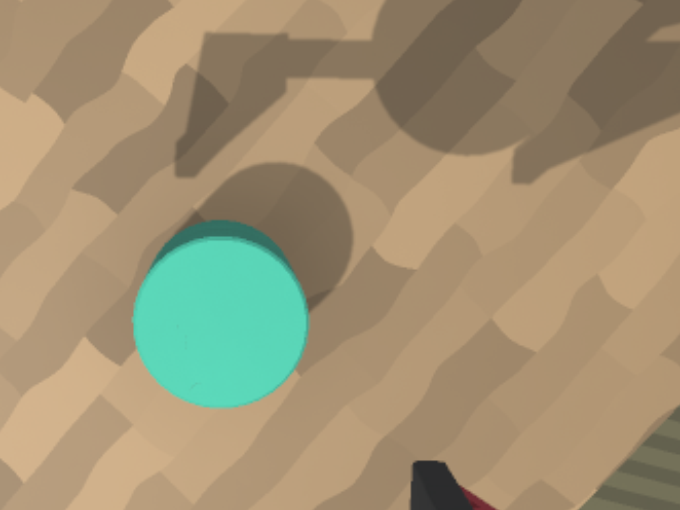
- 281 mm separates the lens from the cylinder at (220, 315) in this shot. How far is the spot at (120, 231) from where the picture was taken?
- Around 320 mm.
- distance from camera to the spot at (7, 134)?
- Around 307 mm.
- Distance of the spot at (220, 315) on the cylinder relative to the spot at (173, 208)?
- Around 63 mm.
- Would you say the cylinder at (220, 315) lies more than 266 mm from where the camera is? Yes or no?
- Yes.
